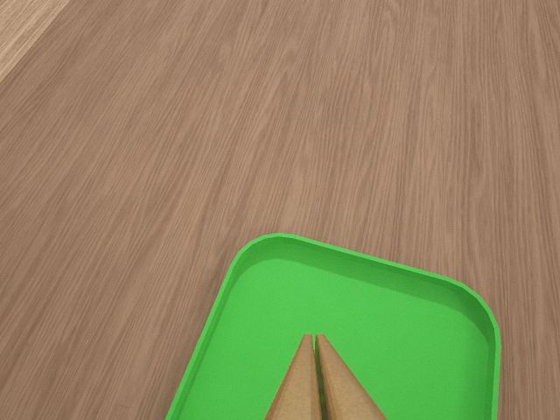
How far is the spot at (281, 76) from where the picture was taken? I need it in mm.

Approx. 356 millimetres

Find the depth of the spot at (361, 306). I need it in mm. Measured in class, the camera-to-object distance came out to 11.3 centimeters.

113 millimetres

